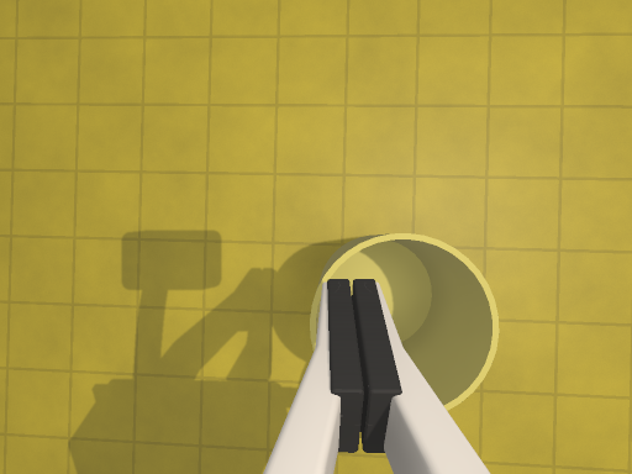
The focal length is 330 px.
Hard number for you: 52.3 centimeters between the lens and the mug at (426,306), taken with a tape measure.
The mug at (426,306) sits 52.3 centimeters from the camera.
